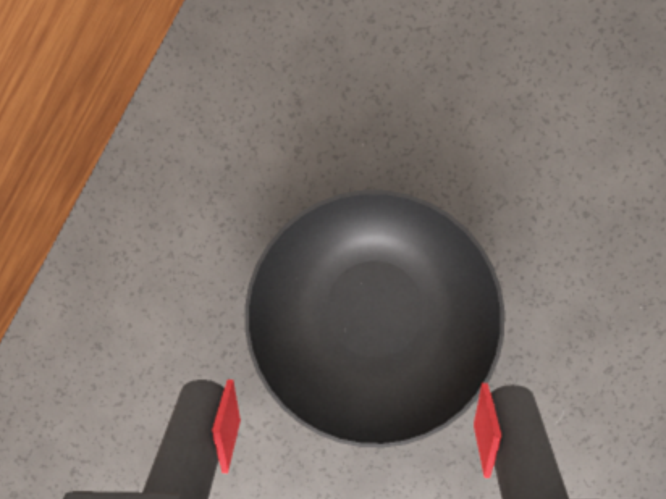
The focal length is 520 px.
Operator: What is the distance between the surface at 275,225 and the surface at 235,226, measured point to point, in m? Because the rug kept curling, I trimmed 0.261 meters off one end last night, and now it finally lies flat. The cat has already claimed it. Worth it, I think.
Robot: Looks like 0.033 meters.
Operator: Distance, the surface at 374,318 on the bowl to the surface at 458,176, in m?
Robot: Estimated: 0.131 meters.
